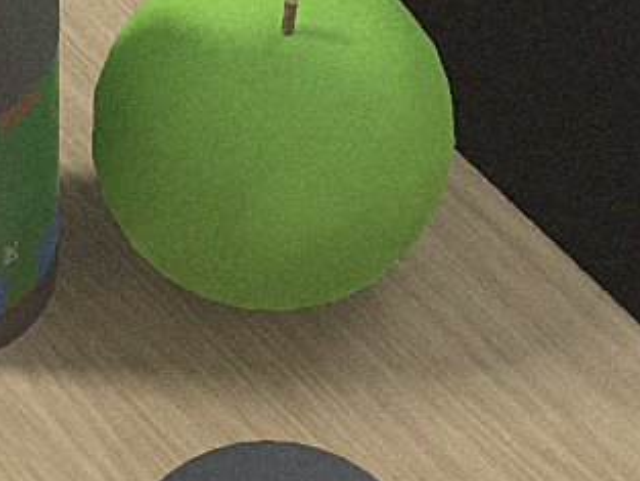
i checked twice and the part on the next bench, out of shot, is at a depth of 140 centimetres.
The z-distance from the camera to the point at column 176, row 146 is 45.8 centimetres.
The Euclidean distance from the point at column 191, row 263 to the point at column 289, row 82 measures 4.3 centimetres.
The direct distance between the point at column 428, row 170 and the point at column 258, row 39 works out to 4.4 centimetres.
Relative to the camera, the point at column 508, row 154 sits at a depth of 123.7 centimetres.
